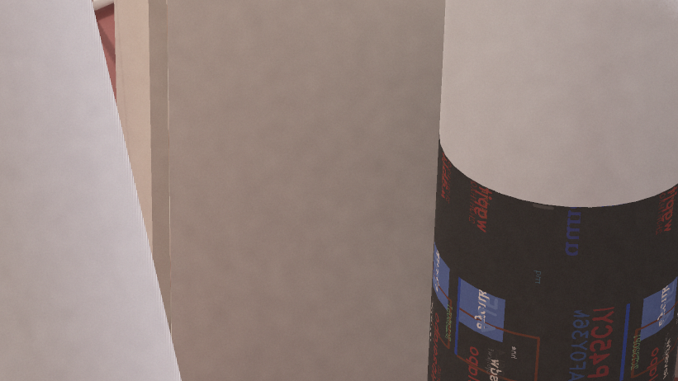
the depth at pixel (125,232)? 57.3cm
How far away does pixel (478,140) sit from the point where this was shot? 84.2cm
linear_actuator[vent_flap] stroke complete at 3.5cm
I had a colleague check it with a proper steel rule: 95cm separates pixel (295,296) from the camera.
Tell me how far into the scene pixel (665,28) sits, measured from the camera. 78.7cm
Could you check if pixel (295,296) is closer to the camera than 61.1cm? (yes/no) no
